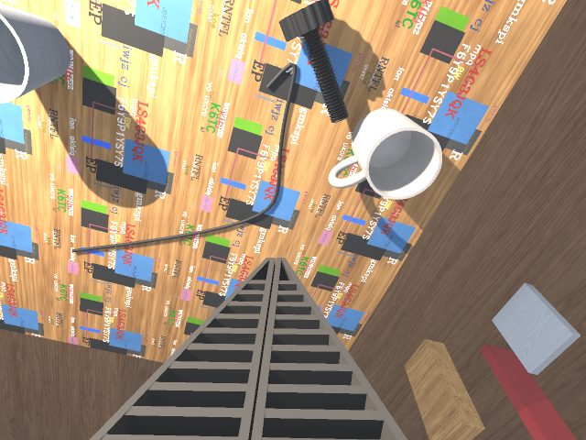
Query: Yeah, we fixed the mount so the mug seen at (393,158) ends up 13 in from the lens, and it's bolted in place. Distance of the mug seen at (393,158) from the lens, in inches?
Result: 13 in
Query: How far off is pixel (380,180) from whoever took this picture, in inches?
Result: 12 in
